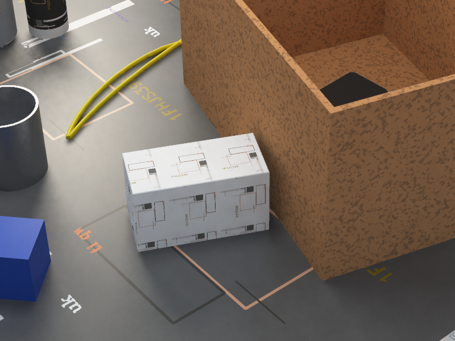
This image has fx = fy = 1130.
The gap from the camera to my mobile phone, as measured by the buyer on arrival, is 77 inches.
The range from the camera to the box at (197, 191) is 47.2 inches.
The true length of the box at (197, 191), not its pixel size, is 6.2 inches.
